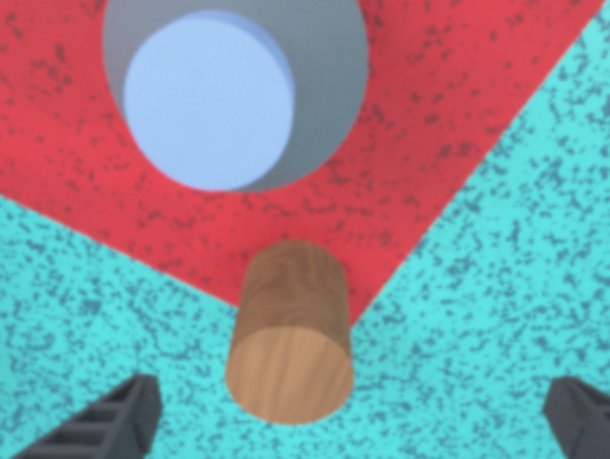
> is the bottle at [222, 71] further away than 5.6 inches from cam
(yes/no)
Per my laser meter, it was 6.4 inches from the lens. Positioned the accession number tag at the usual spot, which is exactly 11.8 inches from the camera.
yes
